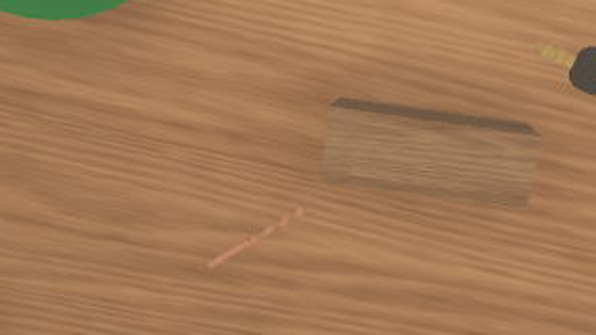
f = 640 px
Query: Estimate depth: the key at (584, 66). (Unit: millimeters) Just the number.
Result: 322
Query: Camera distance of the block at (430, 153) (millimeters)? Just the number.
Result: 305
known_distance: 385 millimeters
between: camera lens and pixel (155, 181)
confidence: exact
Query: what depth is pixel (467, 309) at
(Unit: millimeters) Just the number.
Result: 364
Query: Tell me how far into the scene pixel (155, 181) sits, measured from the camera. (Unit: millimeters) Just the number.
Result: 385
